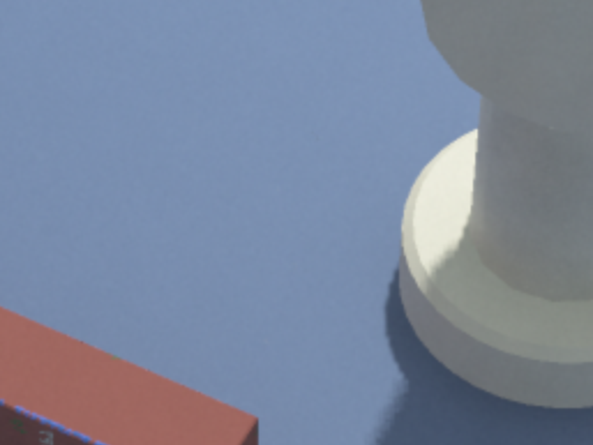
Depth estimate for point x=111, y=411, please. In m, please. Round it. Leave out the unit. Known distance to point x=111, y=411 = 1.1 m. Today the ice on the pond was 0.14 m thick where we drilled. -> 1.1
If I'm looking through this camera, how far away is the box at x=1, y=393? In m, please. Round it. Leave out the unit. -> 1.1
